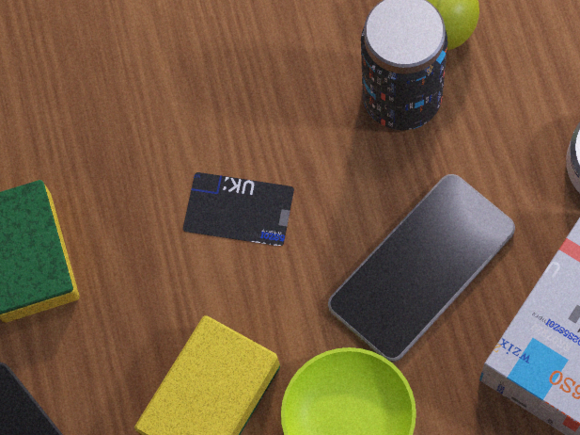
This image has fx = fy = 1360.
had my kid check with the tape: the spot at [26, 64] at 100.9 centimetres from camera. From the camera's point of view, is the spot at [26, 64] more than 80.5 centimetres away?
yes

